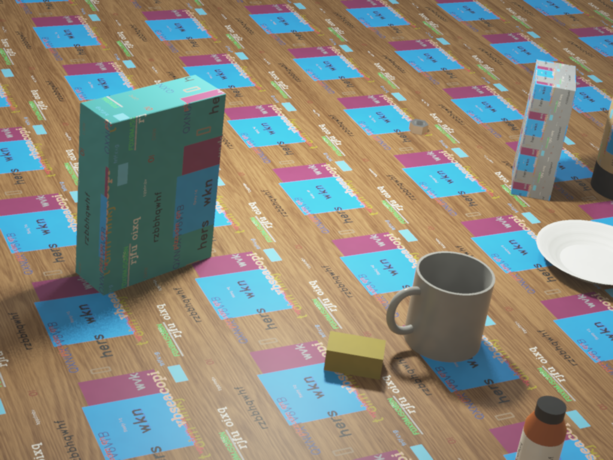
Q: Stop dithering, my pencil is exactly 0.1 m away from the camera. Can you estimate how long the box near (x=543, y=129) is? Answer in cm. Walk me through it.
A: Distance ≈ 182.7 cm
Endpoints: (529, 197), (559, 63)
Apparent size = sqrt((559 - 529)^2 + (197 - 63)^2) = 137 px
Focal length ≈ 1270 px
Actual size = distance * apparent size / focal length = 182.7 * 137 / 1270 = 19.7 cm
